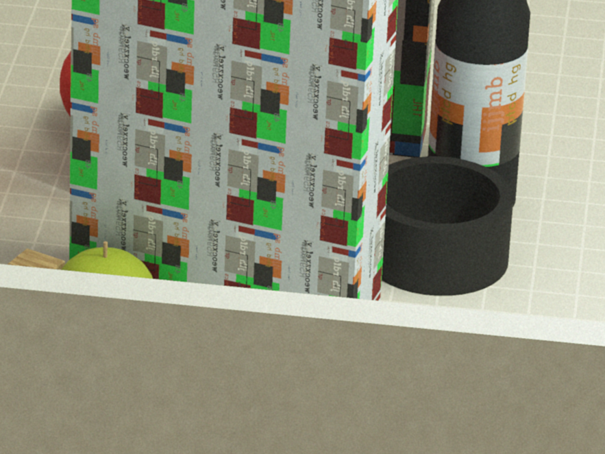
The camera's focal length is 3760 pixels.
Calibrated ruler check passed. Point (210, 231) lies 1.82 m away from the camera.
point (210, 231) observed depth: 1.82 m.
